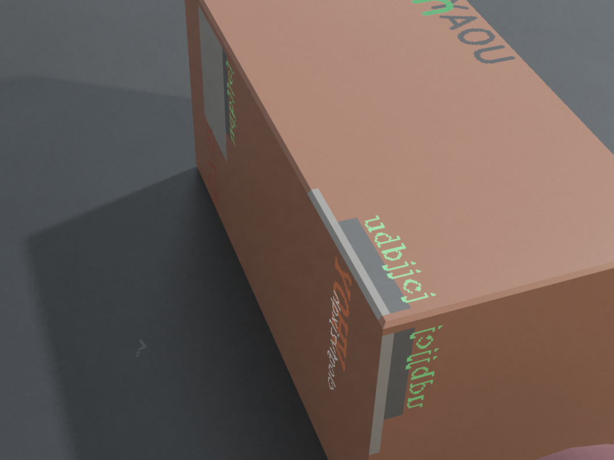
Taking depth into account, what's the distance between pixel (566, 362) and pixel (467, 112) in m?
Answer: That's roughly 0.06 meters.
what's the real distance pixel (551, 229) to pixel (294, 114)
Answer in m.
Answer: Around 0.06 meters.
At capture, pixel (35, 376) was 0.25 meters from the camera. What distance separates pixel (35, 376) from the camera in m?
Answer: It's 0.25 meters away.
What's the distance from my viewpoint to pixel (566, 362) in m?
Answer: It's 0.2 meters away.
